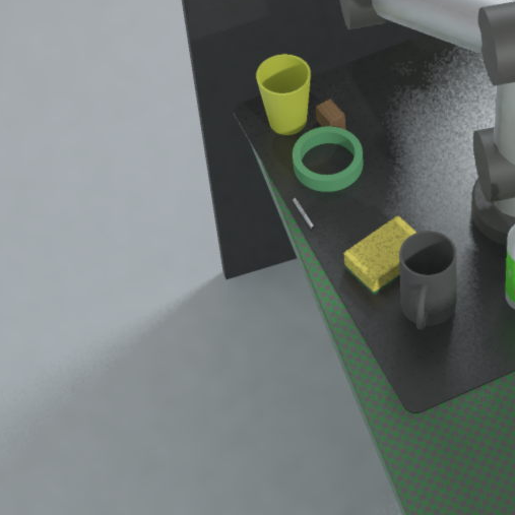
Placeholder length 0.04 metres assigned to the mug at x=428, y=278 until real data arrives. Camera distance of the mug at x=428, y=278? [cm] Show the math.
Real size: about 12.5 cm
Opposite edges: (428, 231), (428, 325)
Apparent size = 325 - 231 = 94 px
Focal length: about 1930 px
Distance = focal length * real size / apparent size = 1930 * 12.5 / 94 = 256.6 cm
